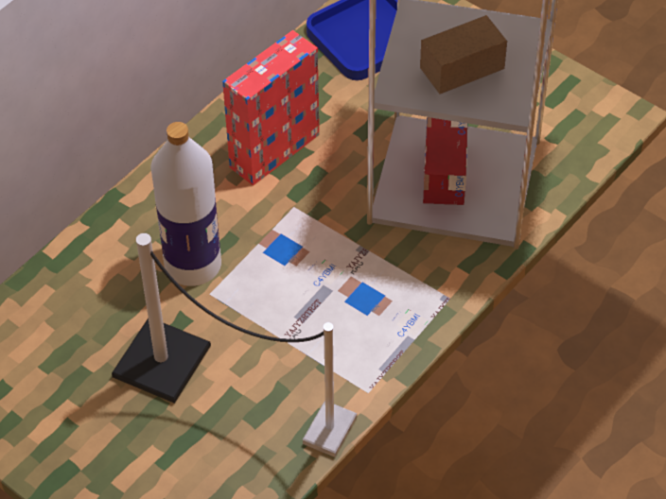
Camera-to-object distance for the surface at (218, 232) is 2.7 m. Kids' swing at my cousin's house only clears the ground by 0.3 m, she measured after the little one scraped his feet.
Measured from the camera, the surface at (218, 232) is 2.7 m away.
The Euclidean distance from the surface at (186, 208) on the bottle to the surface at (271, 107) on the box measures 0.3 m.
